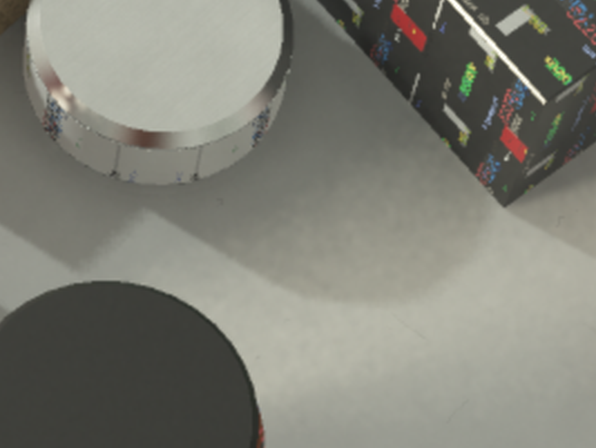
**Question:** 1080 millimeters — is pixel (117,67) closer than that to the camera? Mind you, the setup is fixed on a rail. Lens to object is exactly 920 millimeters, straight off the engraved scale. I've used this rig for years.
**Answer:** yes

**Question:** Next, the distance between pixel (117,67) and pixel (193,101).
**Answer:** 21 millimeters

